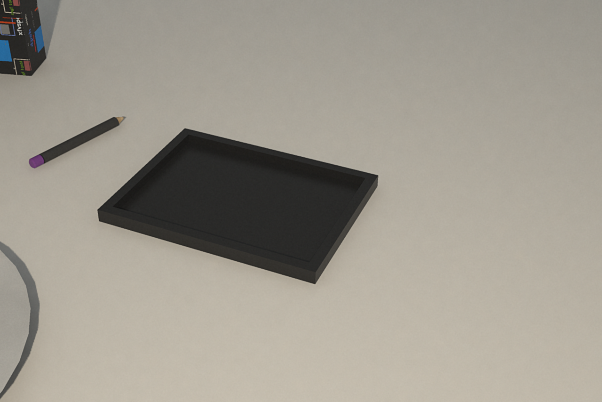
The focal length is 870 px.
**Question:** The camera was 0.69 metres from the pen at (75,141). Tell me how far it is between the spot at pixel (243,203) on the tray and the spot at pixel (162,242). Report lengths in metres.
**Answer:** 0.069 metres

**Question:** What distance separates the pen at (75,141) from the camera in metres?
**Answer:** 0.69 metres

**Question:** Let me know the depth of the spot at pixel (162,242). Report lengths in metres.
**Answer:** 0.597 metres

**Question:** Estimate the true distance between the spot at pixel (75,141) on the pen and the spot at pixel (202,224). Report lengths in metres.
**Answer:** 0.151 metres

